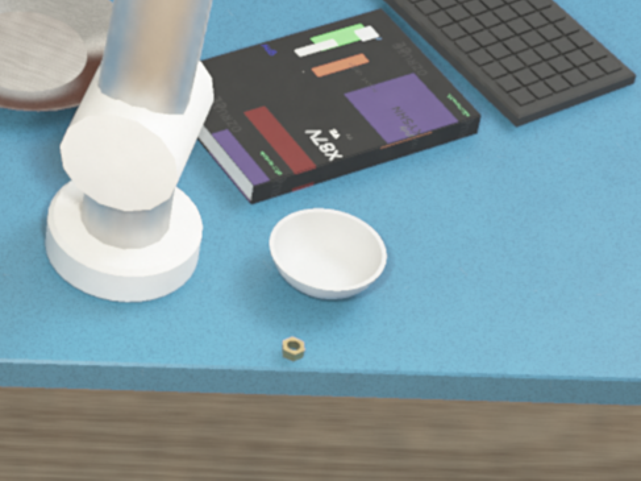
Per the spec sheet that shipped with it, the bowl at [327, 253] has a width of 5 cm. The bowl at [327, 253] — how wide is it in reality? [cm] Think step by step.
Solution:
True size ≈ 5.0 cm (given)
No estimate is needed, so the answer is 5.0 cm.
